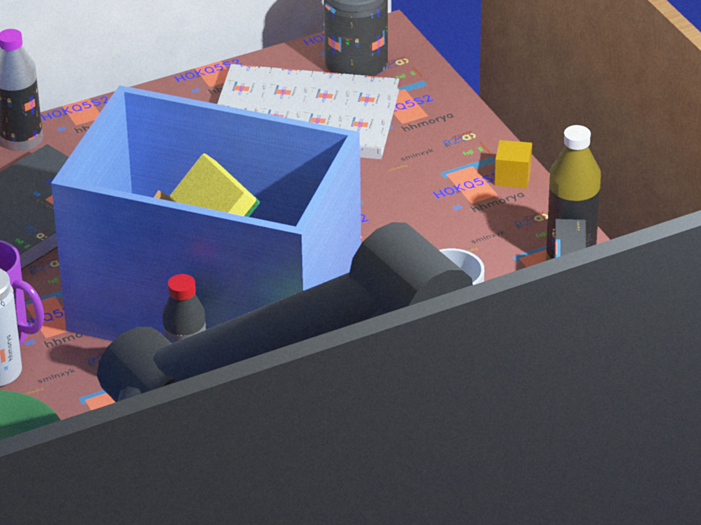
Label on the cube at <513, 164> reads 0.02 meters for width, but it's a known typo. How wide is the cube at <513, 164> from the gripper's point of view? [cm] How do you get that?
Distance ≈ 340.3 cm
Endpoints: (496, 162), (530, 165)
Size in pixels = √((530 - 496)² + (165 - 162)²) = 34 px
Focal length ≈ 2720 px
Actual size = distance × size in pixels / focal length = 340.3 × 34 / 2720 = 4.3 cm
